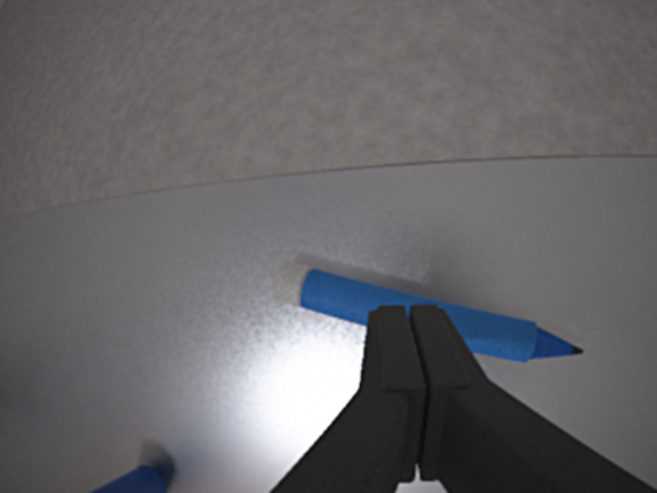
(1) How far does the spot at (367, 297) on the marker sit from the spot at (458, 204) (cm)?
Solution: 5 cm
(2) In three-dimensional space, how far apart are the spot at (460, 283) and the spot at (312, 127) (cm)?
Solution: 102 cm
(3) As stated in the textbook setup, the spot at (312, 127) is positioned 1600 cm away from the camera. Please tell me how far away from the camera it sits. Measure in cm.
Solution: I think there's been a mix-up: it looks like 106.7 cm, not 1600 cm.
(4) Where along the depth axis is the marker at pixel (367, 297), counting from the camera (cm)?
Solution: 12 cm
